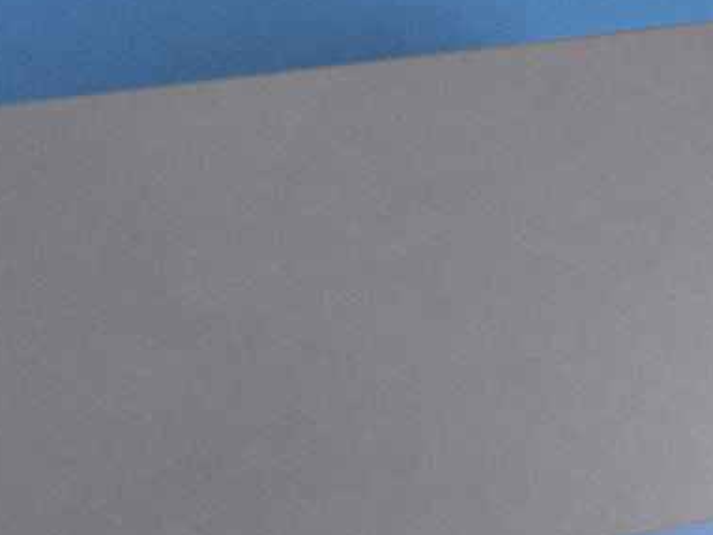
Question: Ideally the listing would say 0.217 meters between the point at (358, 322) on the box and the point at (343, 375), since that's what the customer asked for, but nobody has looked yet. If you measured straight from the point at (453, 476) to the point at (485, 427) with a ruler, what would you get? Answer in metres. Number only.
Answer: 0.012

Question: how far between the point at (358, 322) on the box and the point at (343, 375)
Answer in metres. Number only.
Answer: 0.011

